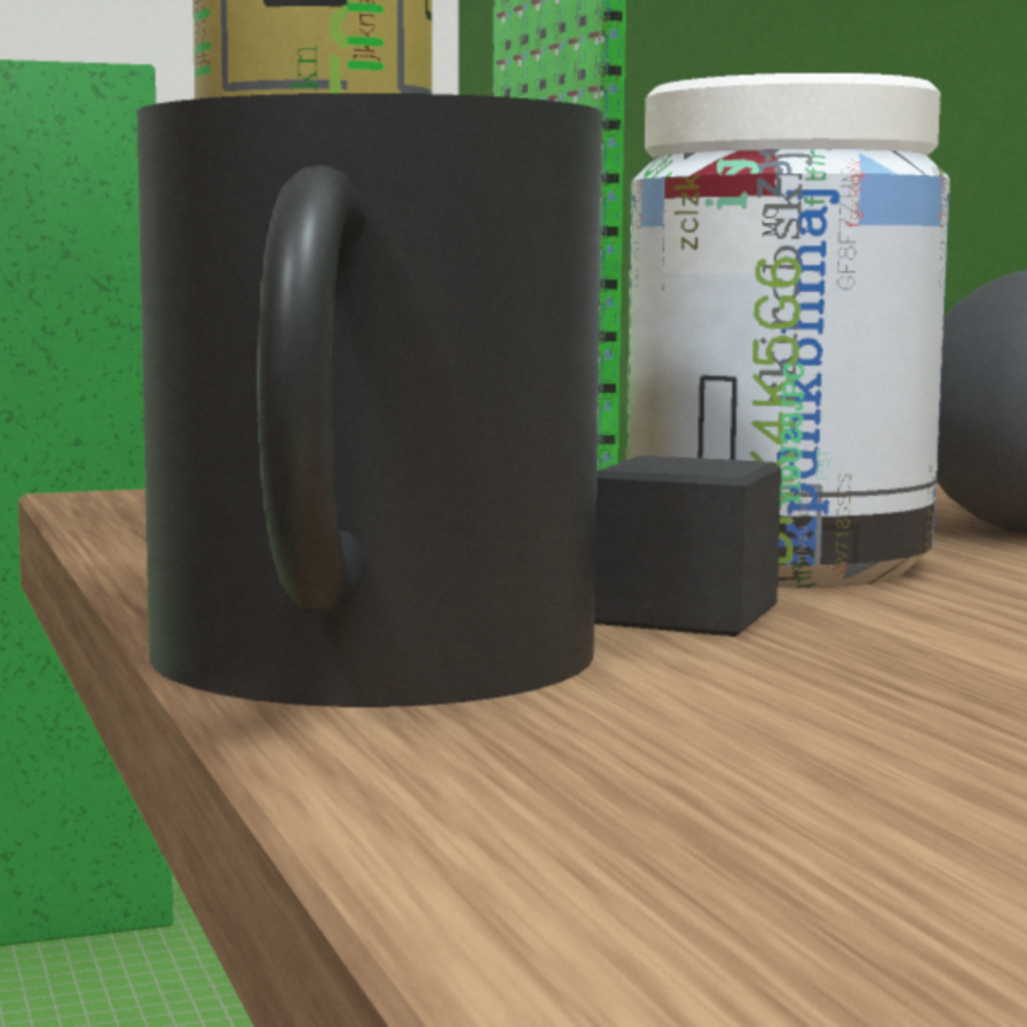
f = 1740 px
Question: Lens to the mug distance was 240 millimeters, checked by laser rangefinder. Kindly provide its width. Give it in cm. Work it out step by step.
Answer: Distance from the camera = 24.0 cm (from the question)
Edges: (143, 400), (597, 400)
Span in the image = 597 - 143 = 454 px
Real span = distance from the camera × span in the image / focal length = 24.0 × 454 / 1740 = 6.3 cm
